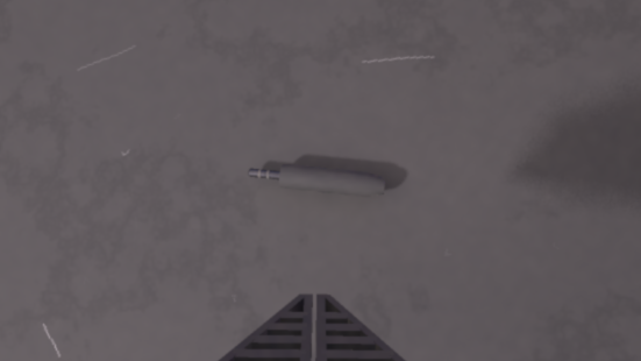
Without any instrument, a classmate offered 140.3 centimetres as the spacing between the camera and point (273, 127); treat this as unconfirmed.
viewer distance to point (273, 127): 19.2 centimetres
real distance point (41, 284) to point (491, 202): 19.3 centimetres
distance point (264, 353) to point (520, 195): 12.4 centimetres
